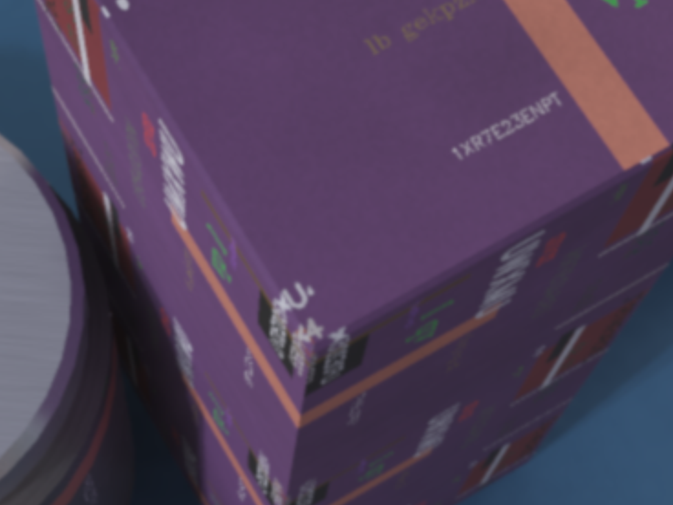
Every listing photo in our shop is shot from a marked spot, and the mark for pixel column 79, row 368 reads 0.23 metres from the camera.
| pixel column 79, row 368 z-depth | 0.23 metres |
